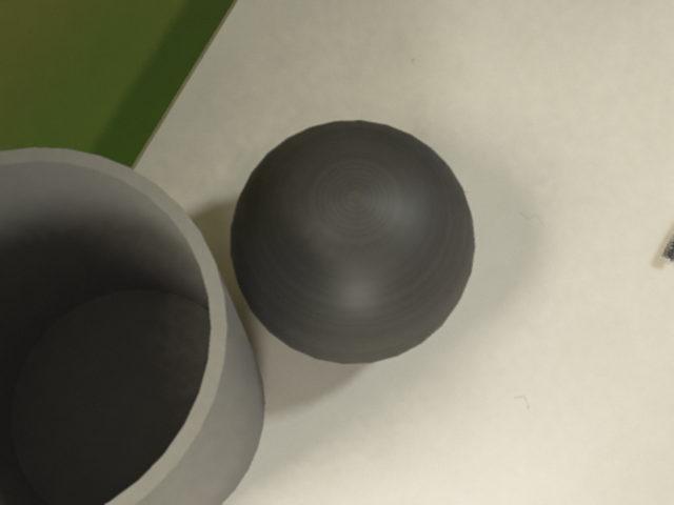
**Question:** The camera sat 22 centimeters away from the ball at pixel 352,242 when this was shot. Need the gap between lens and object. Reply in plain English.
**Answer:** The distance from the camera to the ball at pixel 352,242 is 22 centimeters.

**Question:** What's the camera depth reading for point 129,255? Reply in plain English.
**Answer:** In camera coordinates, point 129,255 has a depth of 24.7 centimeters.

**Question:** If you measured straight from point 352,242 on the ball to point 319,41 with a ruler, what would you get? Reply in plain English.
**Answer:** The 3D distance between point 352,242 on the ball and point 319,41 comes to 12.3 centimeters.

